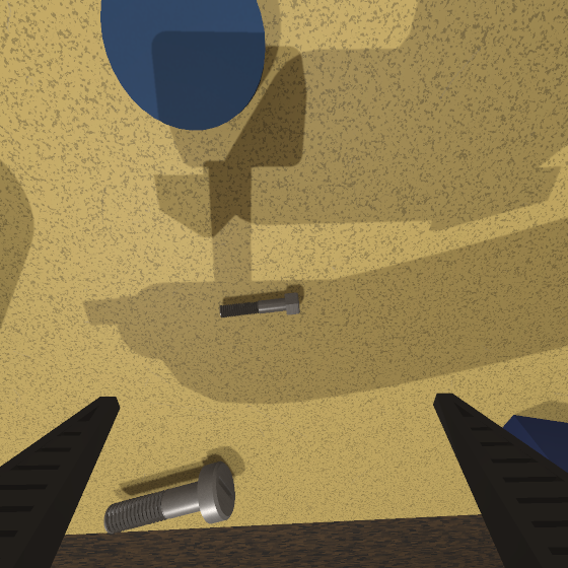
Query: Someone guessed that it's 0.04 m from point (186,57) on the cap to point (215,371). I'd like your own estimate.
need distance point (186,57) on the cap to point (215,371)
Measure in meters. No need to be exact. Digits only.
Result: 0.13
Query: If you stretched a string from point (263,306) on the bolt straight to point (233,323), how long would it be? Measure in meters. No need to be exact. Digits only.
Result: 0.02
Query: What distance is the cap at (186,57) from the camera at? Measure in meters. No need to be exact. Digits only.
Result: 0.09
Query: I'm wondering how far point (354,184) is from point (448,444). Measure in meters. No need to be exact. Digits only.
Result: 0.18
